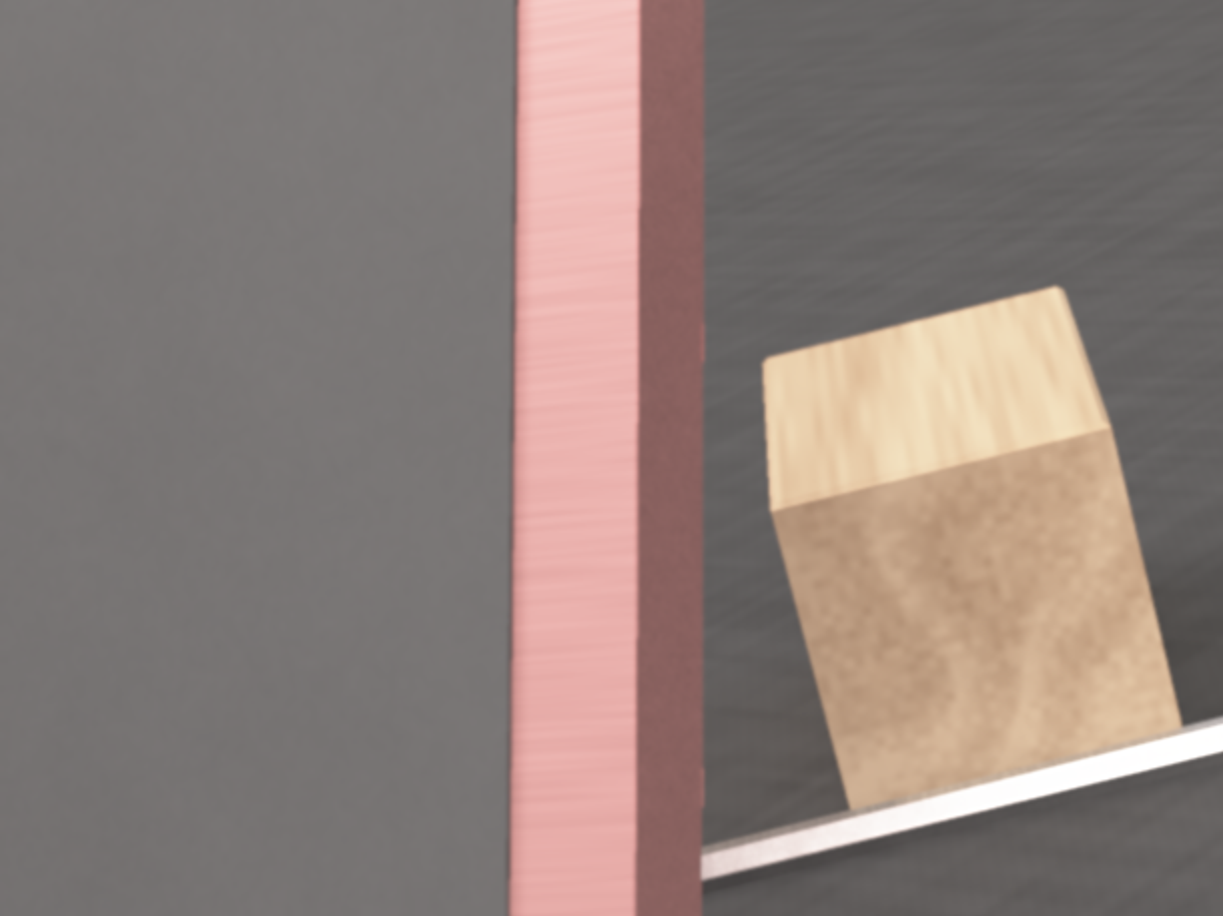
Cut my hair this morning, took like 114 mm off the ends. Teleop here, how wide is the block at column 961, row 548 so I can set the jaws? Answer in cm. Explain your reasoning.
Distance from the camera ~ 46.1 cm
Edge pixels: (793, 588), (1127, 504)
Size in pixels = sqrt((1127 - 793)**2 + (588 - 504)**2) = 344 px
Focal length ~ 4050 px
True size = distance from the camera * size in pixels / focal length = 46.1 * 344 / 4050 = 3.9 cm
